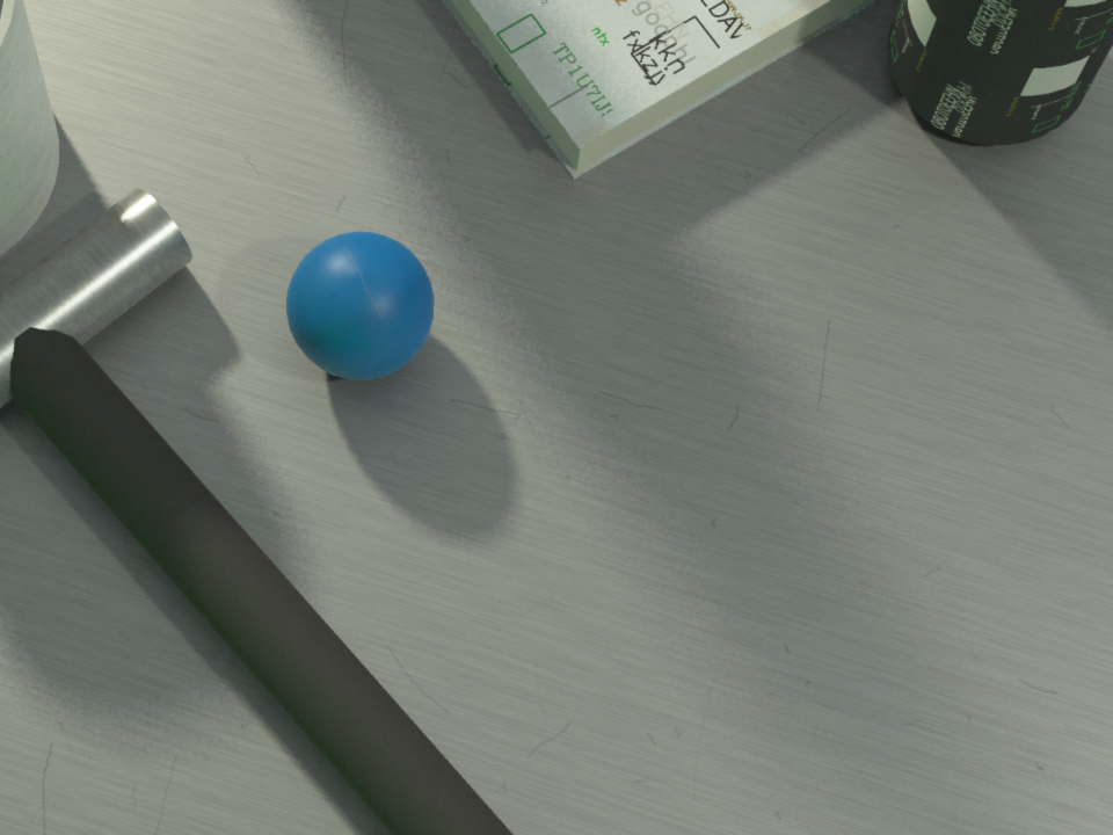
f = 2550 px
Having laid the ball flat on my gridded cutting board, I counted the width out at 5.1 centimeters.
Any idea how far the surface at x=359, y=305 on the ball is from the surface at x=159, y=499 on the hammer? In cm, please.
9.6 centimeters
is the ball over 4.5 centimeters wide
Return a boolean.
true
